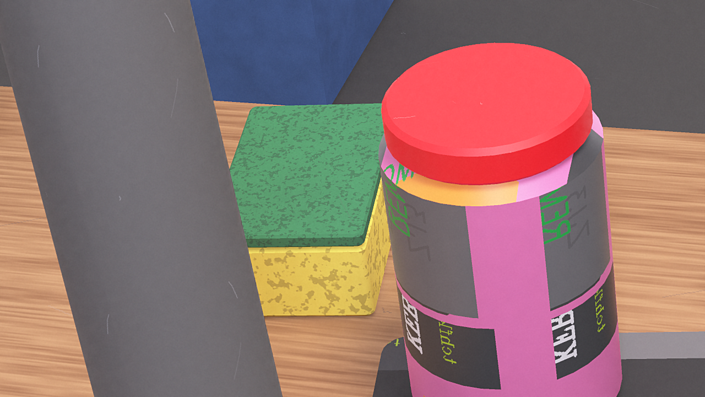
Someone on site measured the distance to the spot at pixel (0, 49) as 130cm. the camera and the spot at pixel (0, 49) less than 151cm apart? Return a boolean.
true
